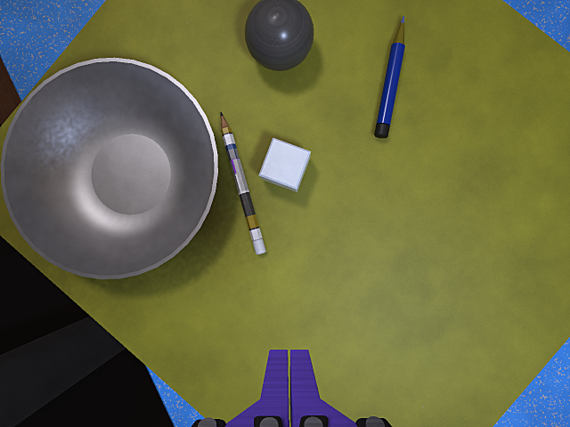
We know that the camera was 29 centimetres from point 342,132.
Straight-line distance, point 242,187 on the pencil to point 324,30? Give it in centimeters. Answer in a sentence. I get 13.6 centimetres.
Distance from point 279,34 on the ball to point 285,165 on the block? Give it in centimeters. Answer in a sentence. It comes to 8.4 centimetres.
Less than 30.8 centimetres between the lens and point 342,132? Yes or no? Yes
